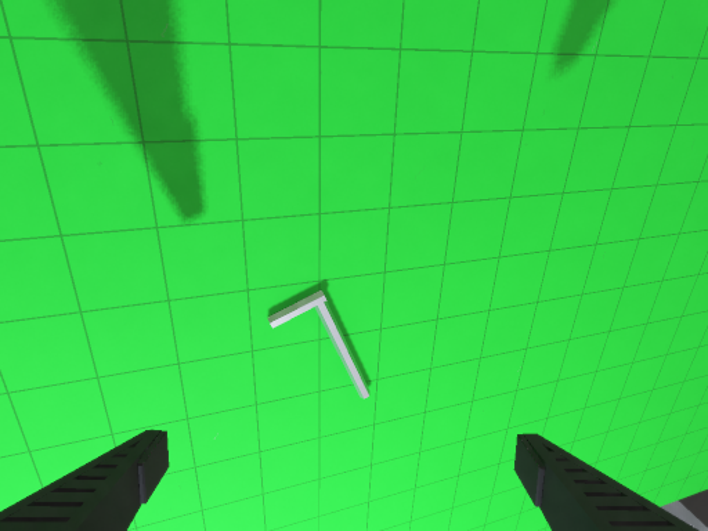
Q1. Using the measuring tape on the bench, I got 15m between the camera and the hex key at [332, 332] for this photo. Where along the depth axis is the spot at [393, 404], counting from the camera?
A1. About 0.253m

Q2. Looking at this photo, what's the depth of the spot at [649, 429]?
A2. About 0.358m

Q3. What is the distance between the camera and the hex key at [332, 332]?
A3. Roughly 0.212m. The 15m figure must have the wrong number or unit.

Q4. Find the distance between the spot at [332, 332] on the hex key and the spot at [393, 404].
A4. About 0.068m

